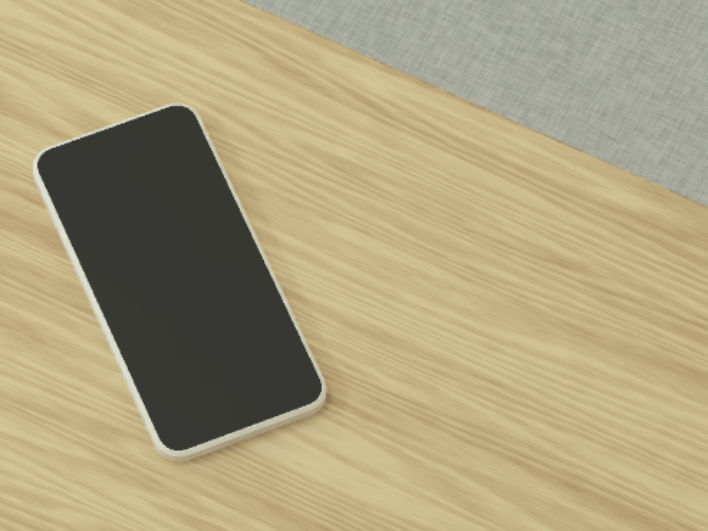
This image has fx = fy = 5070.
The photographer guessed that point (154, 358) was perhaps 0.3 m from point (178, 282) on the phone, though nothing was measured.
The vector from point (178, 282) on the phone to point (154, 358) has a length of 0.04 m.
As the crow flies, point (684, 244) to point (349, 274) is 0.14 m.
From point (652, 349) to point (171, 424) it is 0.21 m.
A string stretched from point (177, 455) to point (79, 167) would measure 0.14 m.
